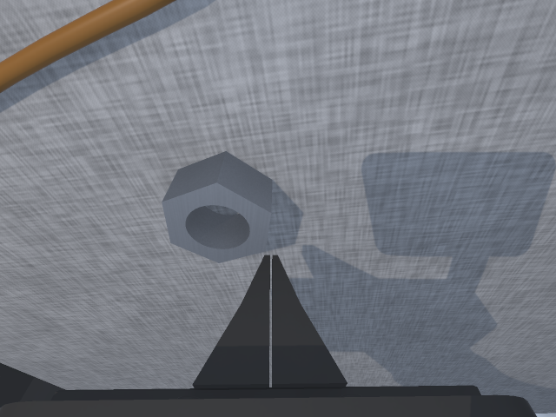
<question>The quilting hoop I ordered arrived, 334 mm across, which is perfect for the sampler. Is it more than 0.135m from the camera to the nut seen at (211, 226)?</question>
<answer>no</answer>
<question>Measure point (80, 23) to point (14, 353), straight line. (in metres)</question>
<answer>As the crow flies, point (80, 23) to point (14, 353) is 0.318m.</answer>
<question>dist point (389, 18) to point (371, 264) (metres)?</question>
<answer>The 3D distance between point (389, 18) and point (371, 264) comes to 0.116m.</answer>
